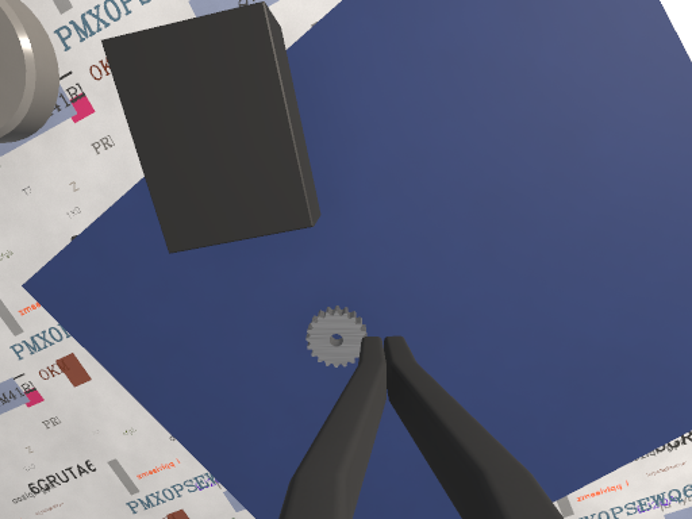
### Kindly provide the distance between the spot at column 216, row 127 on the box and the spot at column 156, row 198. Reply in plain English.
The vector from the spot at column 216, row 127 on the box to the spot at column 156, row 198 has a length of 5.1 cm.

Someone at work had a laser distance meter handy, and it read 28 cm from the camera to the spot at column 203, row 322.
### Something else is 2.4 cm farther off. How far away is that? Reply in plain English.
That comes to 30.4 cm.

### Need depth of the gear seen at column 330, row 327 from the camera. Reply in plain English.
The depth of the gear seen at column 330, row 327 is 26.6 cm.

